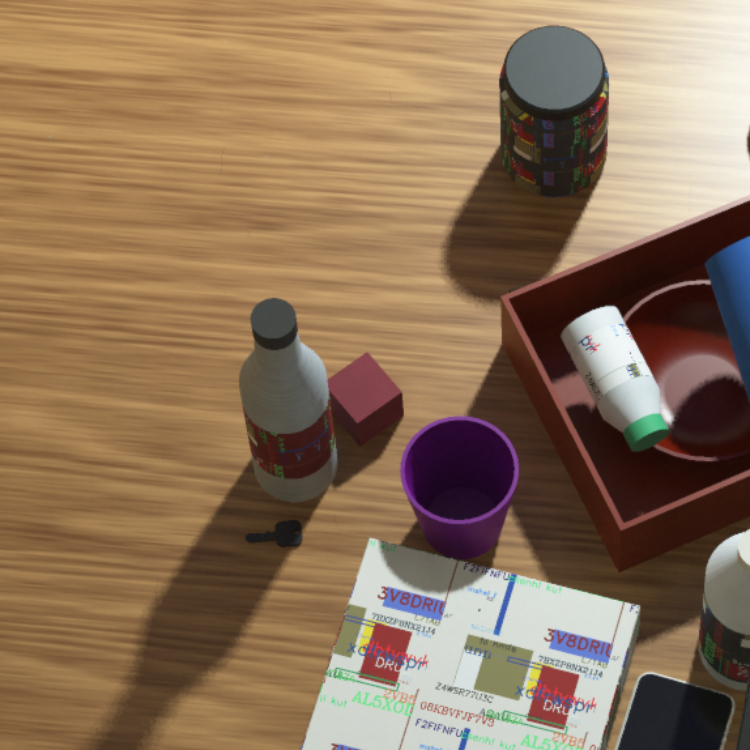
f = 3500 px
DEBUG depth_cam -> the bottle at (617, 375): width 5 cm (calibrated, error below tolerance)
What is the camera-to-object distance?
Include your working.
Physical size = 5.0 cm (your figure)
Edges: (591, 394), (646, 365)
Size in pixels = √((646 − 591)² + (394 − 365)²) = 62 px
Depth = focal length × physical size / size in pixels = 3500 × 5.0 / 62 = 282.3 cm
